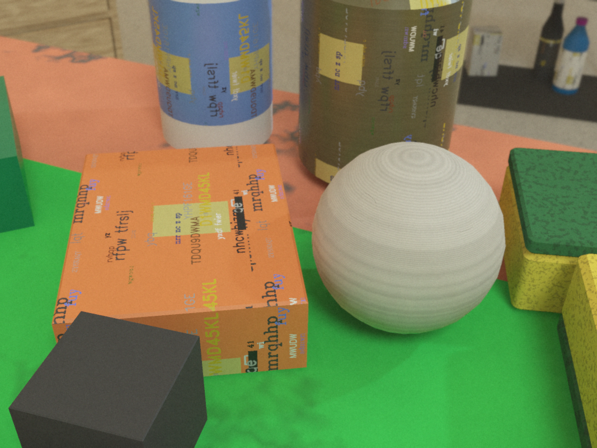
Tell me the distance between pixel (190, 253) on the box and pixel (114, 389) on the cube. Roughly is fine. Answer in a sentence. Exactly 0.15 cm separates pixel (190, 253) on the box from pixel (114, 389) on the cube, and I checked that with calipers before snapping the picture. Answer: About 6 cm, going by the photo. Is 0.15 cm a typo?
